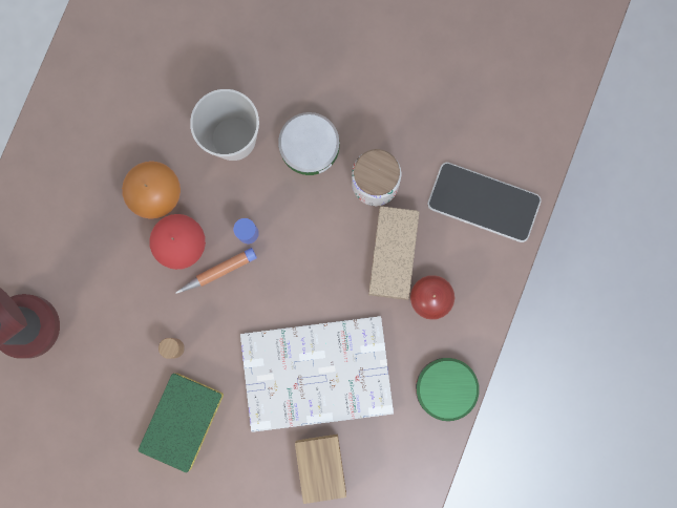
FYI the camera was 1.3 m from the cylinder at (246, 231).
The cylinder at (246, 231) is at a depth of 1.3 m.
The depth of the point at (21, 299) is 1.31 m.
